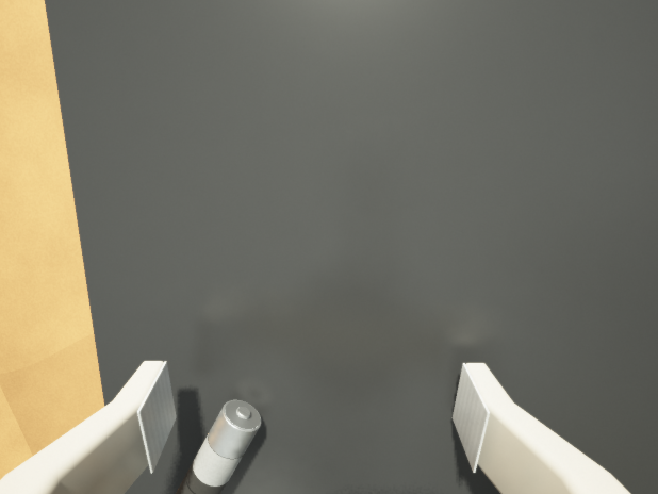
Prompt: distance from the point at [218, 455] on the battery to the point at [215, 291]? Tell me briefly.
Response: My estimate is 0.054 m.

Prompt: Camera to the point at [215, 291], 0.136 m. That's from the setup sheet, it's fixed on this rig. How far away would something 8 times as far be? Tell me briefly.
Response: It works out to 1.088 m.

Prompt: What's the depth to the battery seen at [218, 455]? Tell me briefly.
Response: The depth is 0.13 m.

